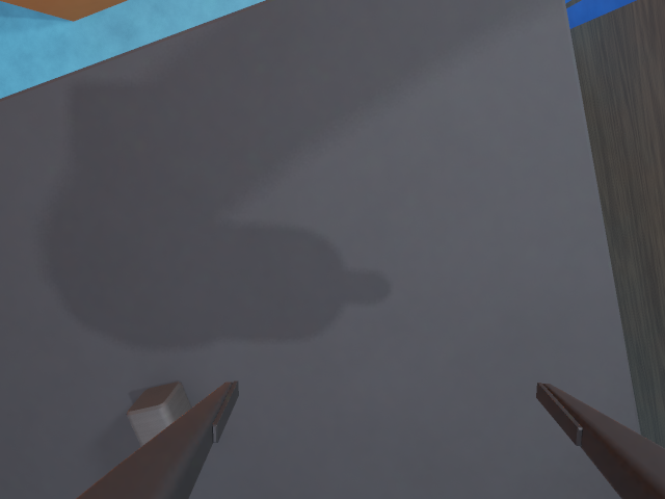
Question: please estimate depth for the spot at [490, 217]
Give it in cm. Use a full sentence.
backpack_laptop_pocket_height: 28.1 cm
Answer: Measured from the camera, the spot at [490, 217] is 25.7 cm away.

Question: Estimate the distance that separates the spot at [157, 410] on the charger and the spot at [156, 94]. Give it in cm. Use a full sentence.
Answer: The distance from the spot at [157, 410] on the charger to the spot at [156, 94] is 17.3 cm.

